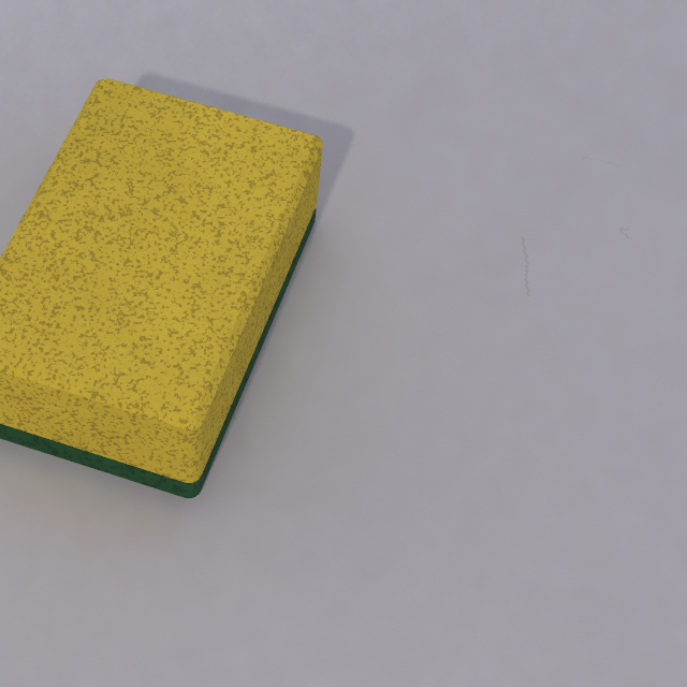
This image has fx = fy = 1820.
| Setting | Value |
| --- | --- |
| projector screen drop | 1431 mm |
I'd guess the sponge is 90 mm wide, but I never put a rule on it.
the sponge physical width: 68 mm
